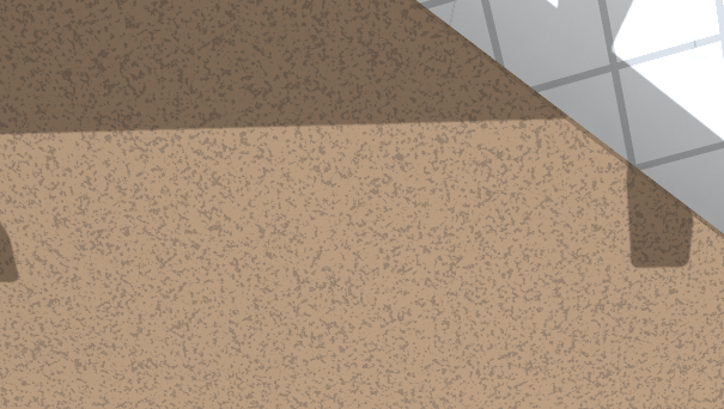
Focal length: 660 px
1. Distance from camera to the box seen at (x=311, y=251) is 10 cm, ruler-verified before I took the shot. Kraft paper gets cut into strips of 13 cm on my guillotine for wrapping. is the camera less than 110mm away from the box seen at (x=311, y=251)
Yes
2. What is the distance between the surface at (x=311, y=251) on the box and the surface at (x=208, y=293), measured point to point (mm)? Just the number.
18
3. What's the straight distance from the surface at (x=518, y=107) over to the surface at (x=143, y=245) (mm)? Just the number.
60
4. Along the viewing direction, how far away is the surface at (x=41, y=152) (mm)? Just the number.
98
